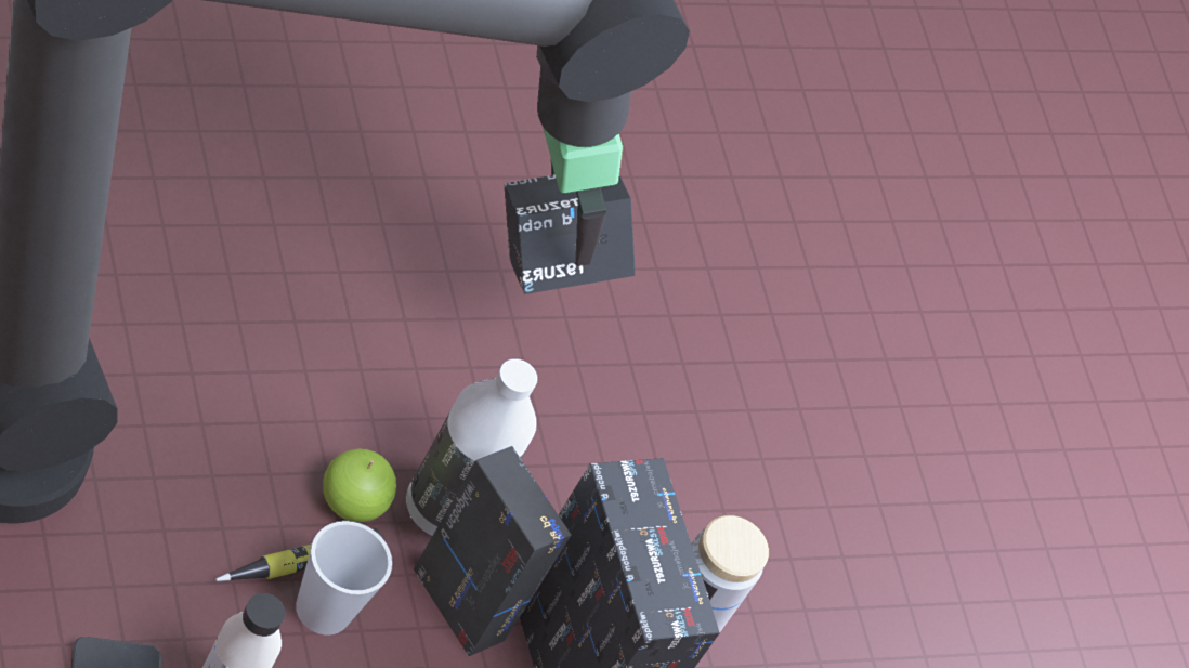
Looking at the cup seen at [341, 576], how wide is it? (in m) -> 0.09
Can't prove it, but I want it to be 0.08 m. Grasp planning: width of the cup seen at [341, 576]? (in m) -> 0.09
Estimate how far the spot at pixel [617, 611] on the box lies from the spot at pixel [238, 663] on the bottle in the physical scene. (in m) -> 0.29
